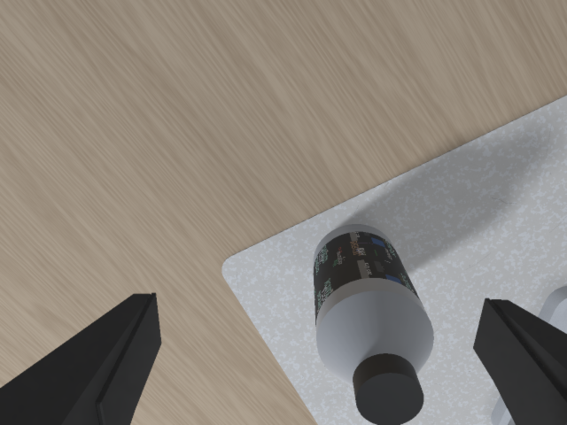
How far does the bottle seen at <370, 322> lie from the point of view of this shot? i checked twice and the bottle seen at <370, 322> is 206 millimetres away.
206 millimetres

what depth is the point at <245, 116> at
~285 millimetres

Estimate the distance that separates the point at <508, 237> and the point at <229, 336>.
~228 millimetres

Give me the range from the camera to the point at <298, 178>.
~298 millimetres

